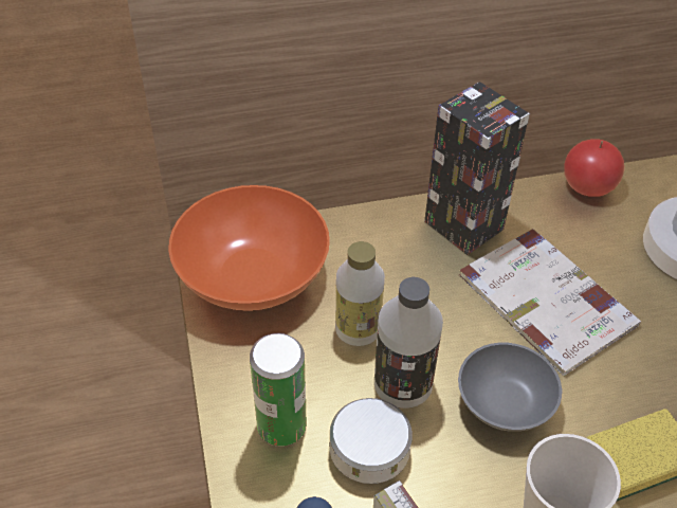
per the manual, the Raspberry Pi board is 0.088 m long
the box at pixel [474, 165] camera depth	1.002 m
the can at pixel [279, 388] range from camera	0.834 m
